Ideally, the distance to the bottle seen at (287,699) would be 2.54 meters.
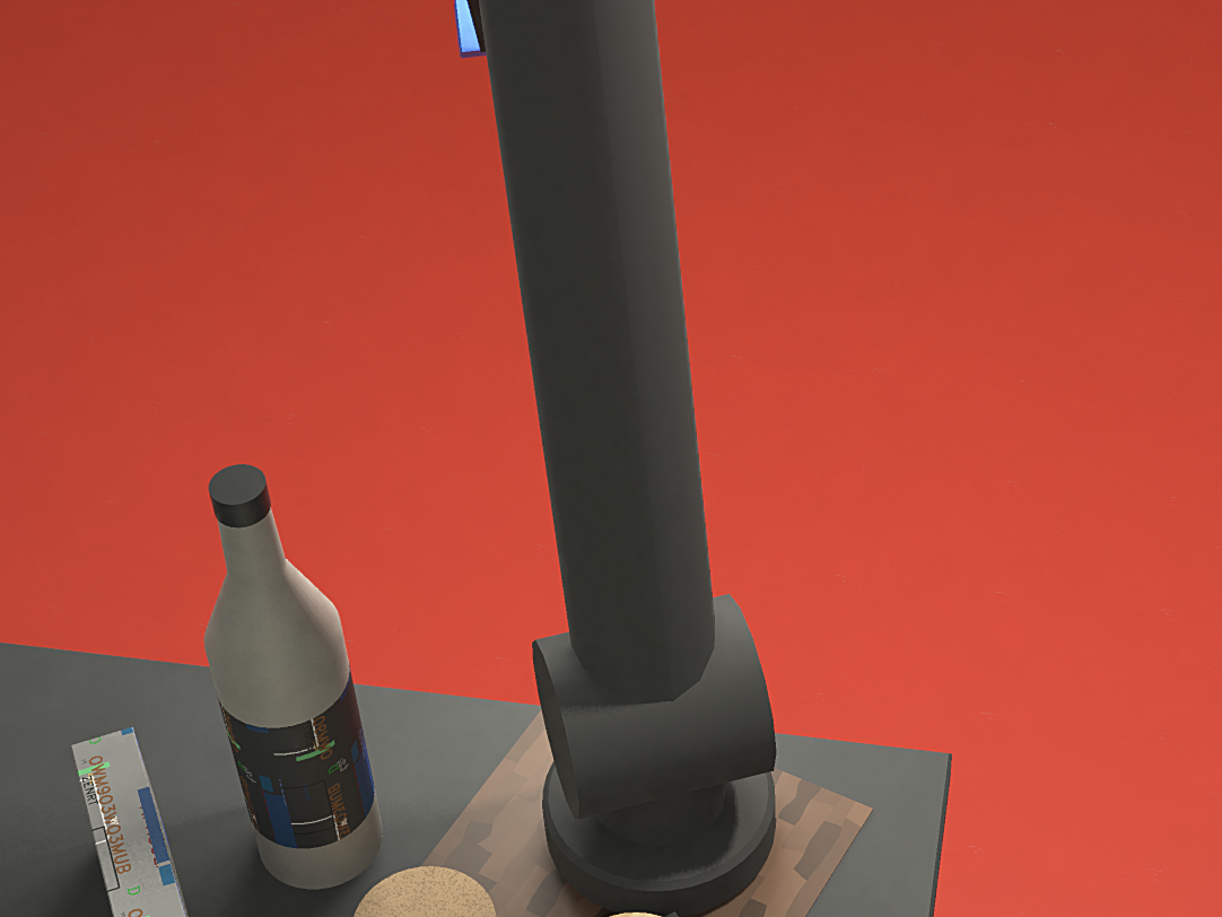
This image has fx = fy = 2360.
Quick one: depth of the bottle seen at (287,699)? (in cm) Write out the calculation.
Real size ≈ 7.4 cm
Edges: (217, 692), (347, 659)
Size in the image = sqrt((347 - 217)^2 + (692 - 659)^2) = 134 px
Depth = focal length * real size / size in the image = 2360 * 7.4 / 134 = 130.3 cm
